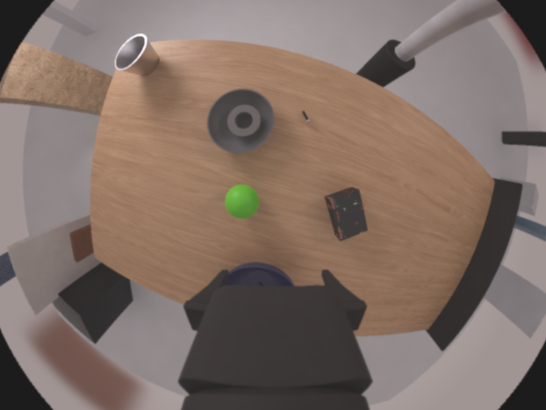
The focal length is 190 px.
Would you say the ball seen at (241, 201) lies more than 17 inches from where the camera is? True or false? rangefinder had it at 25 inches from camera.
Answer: true
